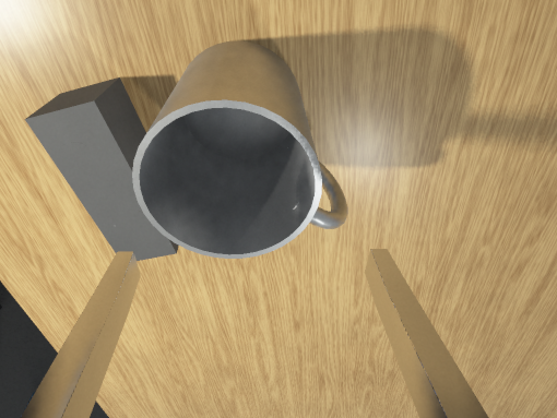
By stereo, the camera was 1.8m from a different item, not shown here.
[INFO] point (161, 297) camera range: 0.356m.
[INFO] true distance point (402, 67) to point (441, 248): 0.174m.
